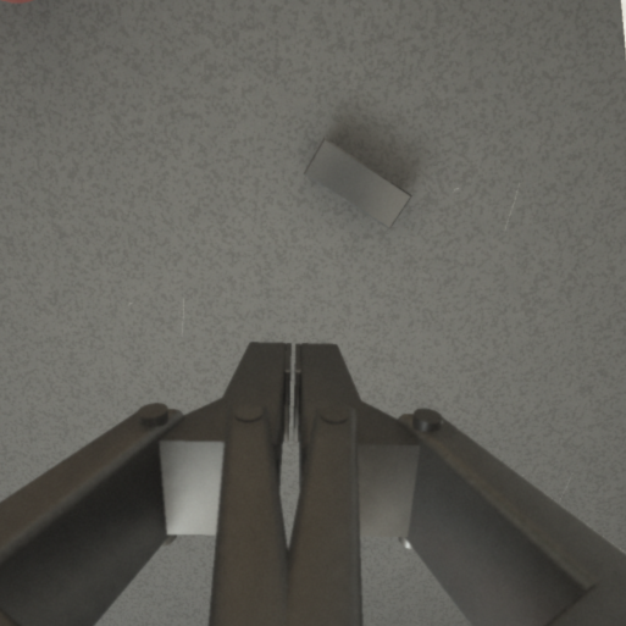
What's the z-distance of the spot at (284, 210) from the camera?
264 millimeters

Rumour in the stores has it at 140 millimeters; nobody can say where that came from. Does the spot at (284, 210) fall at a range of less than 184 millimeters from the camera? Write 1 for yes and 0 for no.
0

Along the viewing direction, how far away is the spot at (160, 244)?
272 millimeters

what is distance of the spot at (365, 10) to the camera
227 millimeters

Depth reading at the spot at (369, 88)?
240 millimeters

